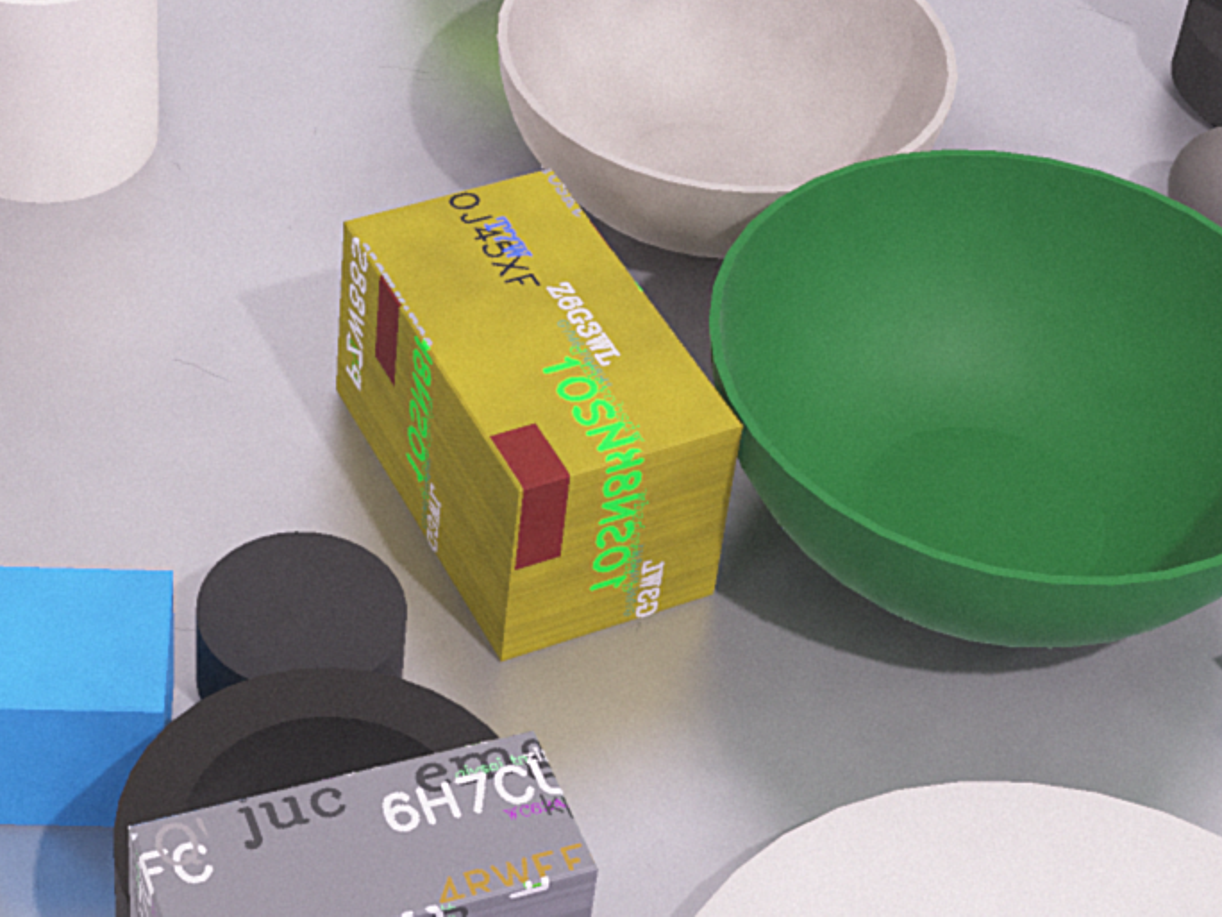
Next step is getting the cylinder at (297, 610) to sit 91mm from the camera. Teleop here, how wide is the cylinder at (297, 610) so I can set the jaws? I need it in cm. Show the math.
Depth ≈ 82.5 cm
Edge pixels: (198, 621), (403, 597)
Size in pixels = √((403 - 198)² + (621 - 597)²) = 206 px
Focal length ≈ 2920 px
Physical size = depth × size in pixels / focal length = 82.5 × 206 / 2920 = 5.8 cm
